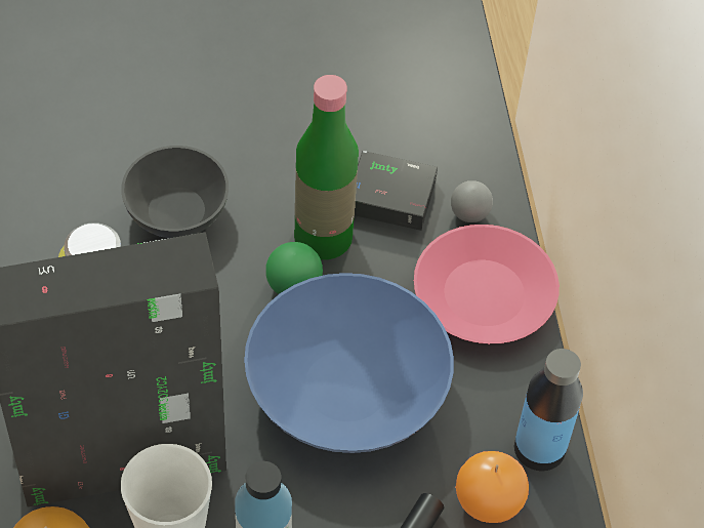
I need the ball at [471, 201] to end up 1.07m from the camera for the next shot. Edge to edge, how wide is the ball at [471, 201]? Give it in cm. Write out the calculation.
Distance ~ 172.3 cm
Endpoints: (451, 201), (492, 201)
Size in pixels = 492 - 451 = 41 px
Focal length ~ 1700 px
Real size = distance * size in pixels / focal length = 172.3 * 41 / 1700 = 4.2 cm
